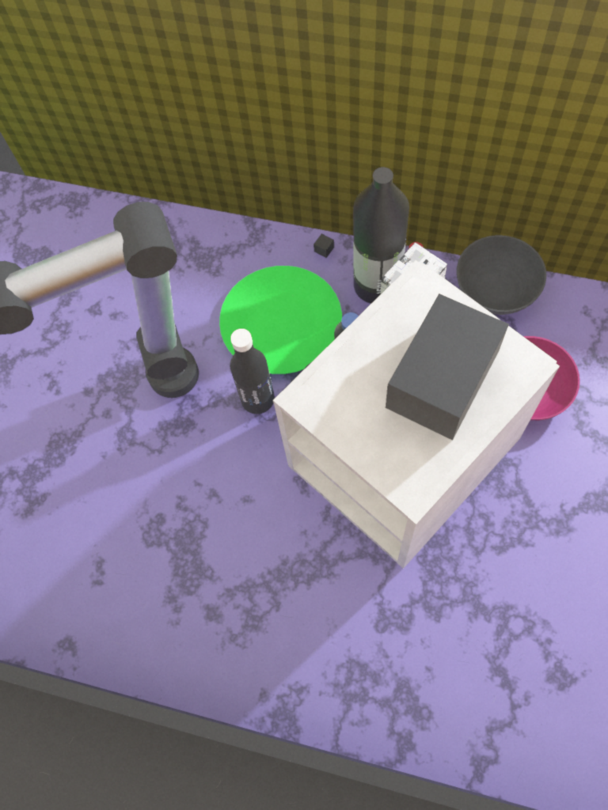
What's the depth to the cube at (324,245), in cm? ~151 cm
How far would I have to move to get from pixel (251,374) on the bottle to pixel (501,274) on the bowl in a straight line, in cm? ~52.9 cm
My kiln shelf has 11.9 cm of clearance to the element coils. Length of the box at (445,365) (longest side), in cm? ~16.7 cm
